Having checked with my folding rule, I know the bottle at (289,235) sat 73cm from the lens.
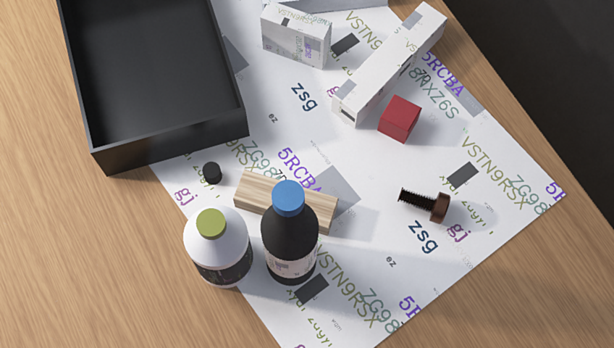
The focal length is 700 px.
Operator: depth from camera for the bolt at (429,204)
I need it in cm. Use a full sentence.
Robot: The z-distance from the camera to the bolt at (429,204) is 90.7 centimeters.
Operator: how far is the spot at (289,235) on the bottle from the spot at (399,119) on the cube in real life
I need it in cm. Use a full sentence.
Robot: Taking depth into account, the spot at (399,119) on the cube and the spot at (289,235) on the bottle are 28.7 centimeters apart.
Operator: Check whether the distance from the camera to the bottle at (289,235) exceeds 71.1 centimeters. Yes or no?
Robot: Yes.
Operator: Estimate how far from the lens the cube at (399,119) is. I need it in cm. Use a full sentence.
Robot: The distance from the camera to the cube at (399,119) is 93.8 centimeters.
